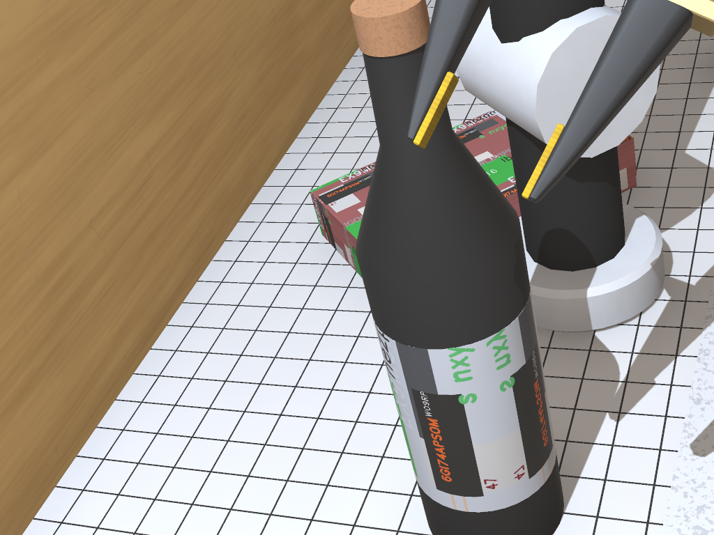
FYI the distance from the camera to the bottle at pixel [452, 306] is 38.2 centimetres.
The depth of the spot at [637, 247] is 56.5 centimetres.
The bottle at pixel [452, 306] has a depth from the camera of 38.2 centimetres.
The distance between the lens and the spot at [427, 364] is 40 centimetres.
